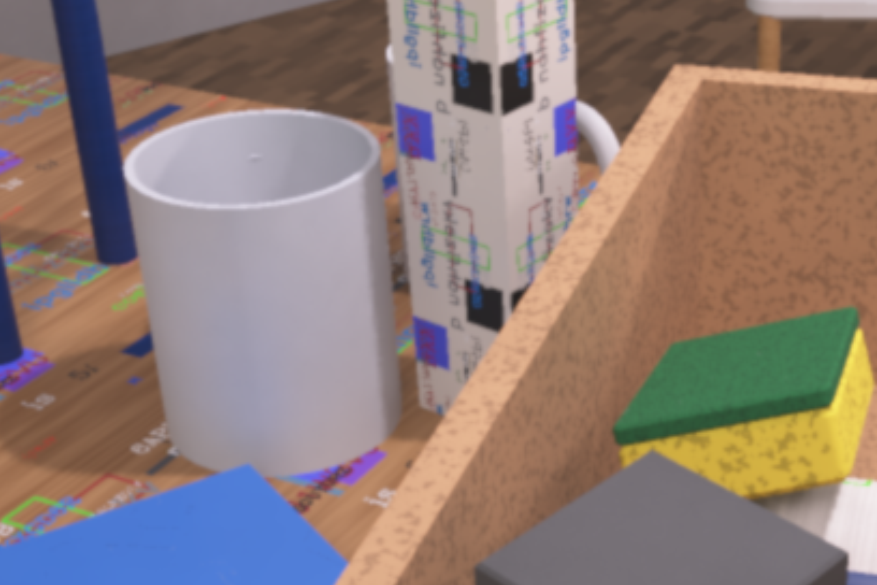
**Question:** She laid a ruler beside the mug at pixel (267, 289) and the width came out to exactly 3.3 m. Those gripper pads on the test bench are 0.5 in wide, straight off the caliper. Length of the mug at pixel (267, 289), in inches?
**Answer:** 5.4 in

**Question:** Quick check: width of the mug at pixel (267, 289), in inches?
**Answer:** It looks closer to 3.3 in, so I'd double-check that 3.3 m.

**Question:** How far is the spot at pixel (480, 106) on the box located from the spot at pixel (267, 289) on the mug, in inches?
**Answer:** 3.7 in

